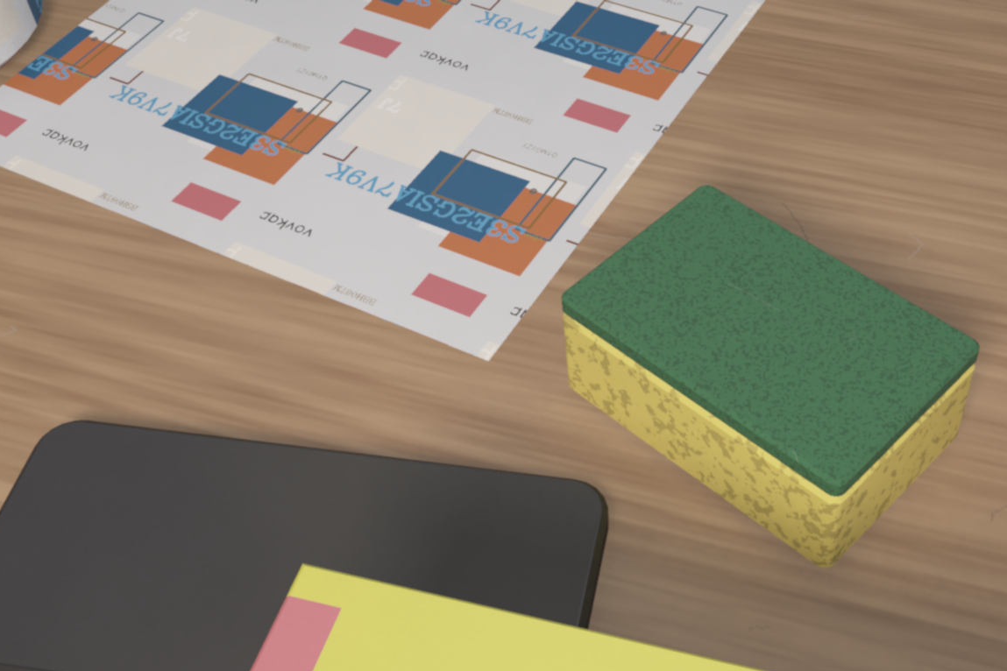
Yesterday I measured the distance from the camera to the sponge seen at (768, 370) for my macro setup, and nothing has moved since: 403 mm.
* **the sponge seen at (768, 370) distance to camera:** 403 mm
